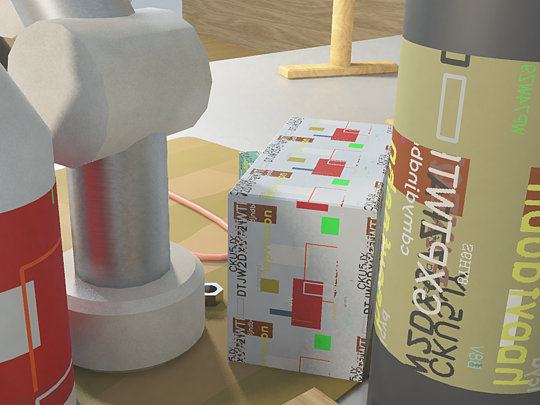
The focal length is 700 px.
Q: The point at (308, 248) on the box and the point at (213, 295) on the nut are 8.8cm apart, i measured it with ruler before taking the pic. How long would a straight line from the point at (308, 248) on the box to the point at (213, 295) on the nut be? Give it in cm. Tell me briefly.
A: 8.8cm
